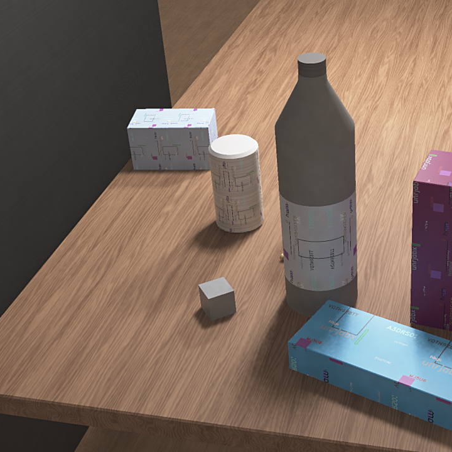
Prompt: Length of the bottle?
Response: Along its longest axis, the bottle measures 0.294 m.

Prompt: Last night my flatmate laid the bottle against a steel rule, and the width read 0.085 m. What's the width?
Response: Width-wise, the bottle comes in at 0.085 m.

